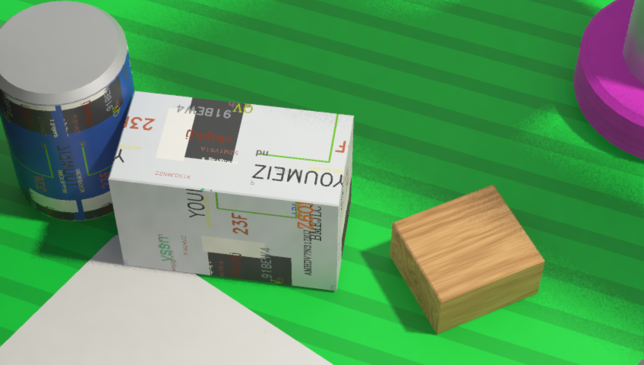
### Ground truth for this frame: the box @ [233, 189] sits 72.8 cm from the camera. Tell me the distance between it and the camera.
72.8 cm

